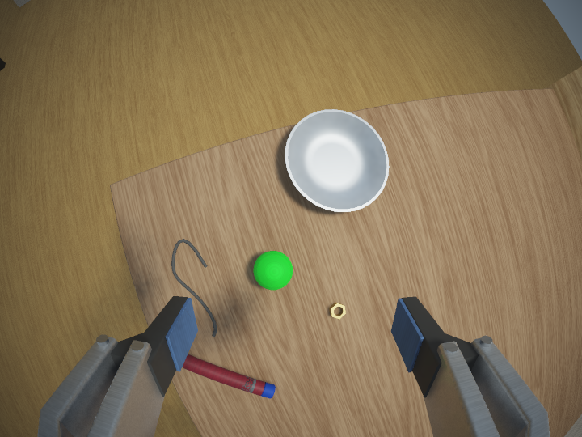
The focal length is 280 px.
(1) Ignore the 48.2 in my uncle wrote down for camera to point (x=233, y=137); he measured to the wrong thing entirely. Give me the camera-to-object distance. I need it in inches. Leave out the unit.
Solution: 41.8
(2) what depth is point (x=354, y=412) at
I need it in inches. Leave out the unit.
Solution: 11.4
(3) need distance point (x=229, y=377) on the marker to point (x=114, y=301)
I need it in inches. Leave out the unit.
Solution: 36.5
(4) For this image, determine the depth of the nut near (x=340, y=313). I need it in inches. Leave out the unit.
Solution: 11.7
